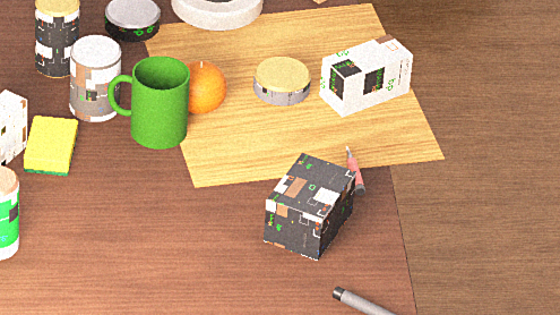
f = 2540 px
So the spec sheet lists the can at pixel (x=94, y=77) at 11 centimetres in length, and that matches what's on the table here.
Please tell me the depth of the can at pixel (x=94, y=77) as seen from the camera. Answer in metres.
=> ~3.19 meters
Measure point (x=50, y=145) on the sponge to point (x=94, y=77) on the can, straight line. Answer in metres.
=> ~0.1 meters
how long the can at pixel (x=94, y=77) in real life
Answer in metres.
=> 0.11 meters
